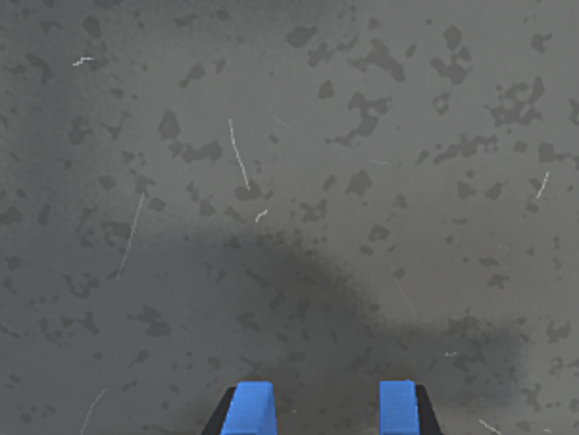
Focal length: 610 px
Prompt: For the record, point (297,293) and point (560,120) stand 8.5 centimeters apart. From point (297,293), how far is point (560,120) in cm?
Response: 8.5 centimeters

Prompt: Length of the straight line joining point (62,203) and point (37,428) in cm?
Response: about 7.7 centimeters

